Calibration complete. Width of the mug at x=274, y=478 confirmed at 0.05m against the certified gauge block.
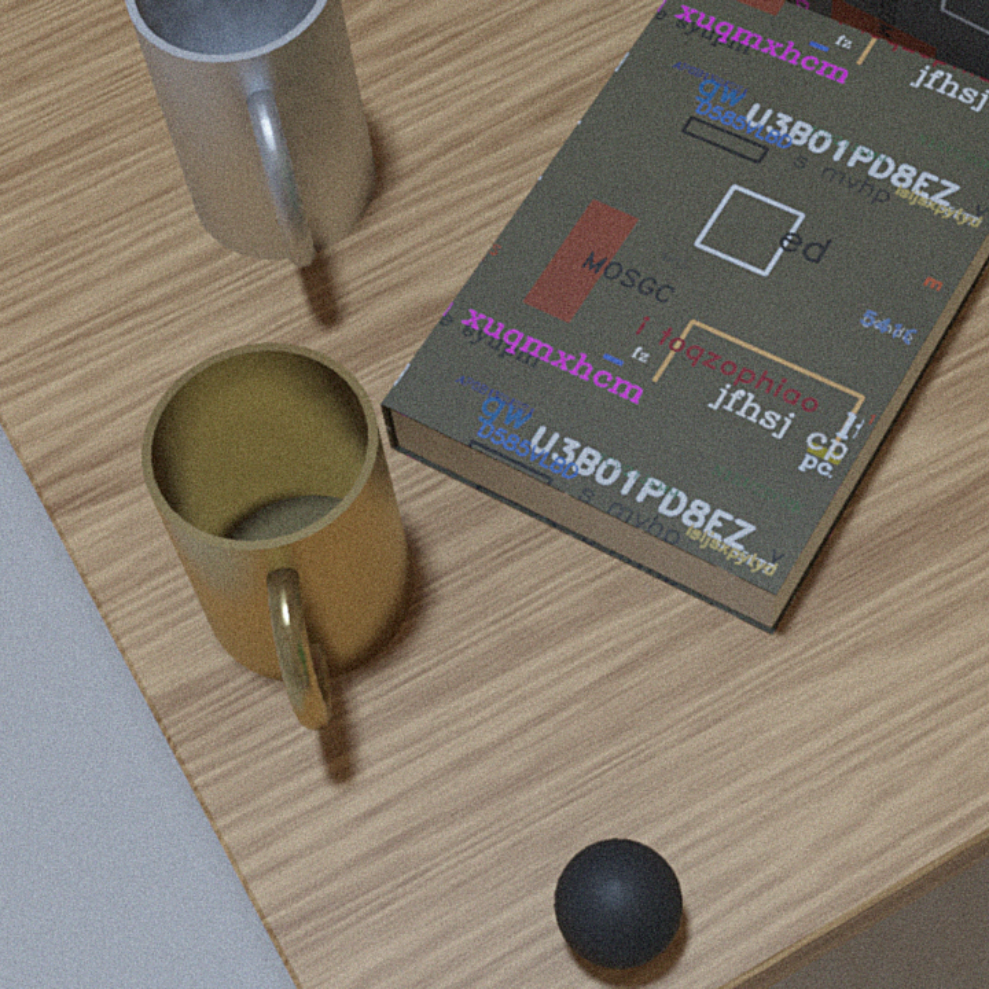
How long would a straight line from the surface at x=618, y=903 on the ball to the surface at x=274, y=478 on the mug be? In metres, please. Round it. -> I get 0.14m.
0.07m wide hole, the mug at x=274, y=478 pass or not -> Yes.
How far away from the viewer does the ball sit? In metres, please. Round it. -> Depth: 0.46m.
